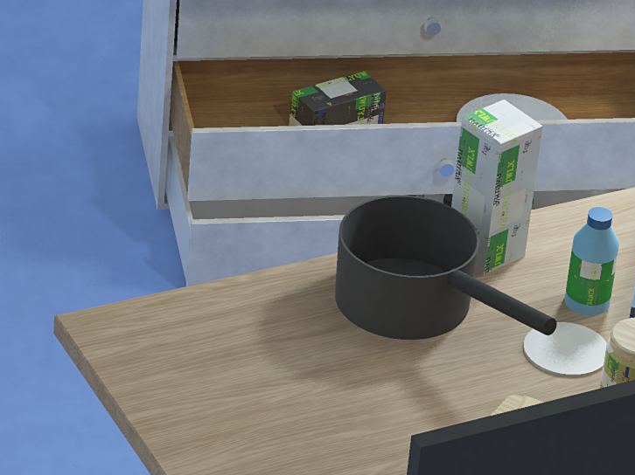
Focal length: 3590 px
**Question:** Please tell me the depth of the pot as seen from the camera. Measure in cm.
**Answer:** 443 centimetres

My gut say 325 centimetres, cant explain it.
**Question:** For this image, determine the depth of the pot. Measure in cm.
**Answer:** 443 centimetres

